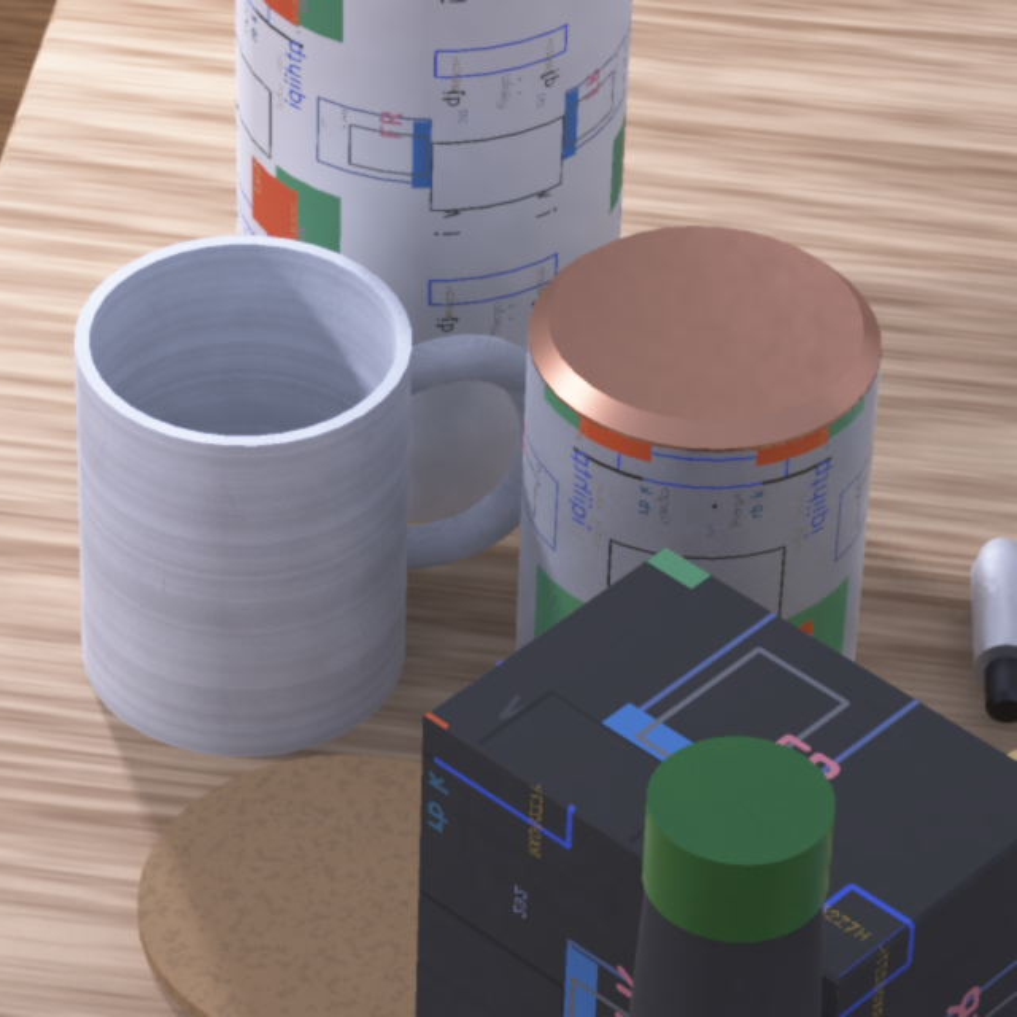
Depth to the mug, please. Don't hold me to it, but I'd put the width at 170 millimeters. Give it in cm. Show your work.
Real span ≈ 10.2 cm
Endpoints: (78, 495), (520, 495)
Span in the image = 520 - 78 = 442 px
Focal length ≈ 5780 px
Depth = focal length * real span / span in the image = 5780 * 10.2 / 442 = 133.4 cm
